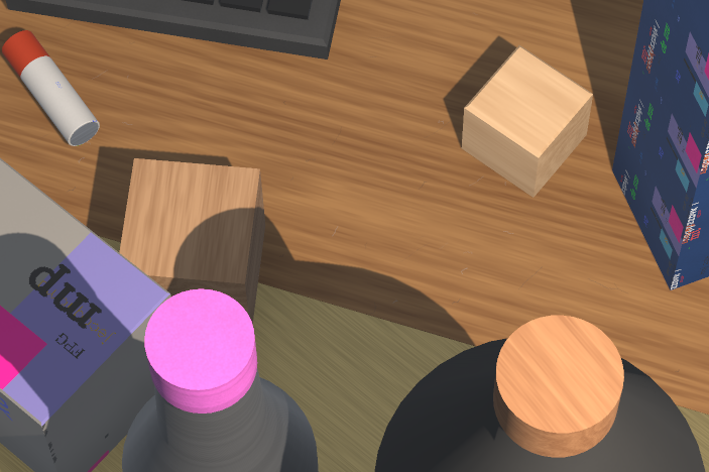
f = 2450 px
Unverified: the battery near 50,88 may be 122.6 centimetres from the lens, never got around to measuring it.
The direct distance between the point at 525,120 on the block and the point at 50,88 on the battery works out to 18.5 centimetres.
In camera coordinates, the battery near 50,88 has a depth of 95 centimetres.
